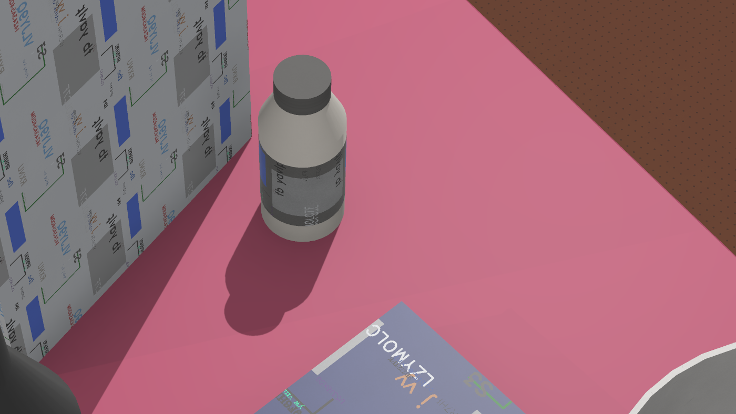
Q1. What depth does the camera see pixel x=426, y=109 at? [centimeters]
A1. 109.7

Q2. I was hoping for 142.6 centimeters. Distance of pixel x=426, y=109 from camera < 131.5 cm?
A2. yes

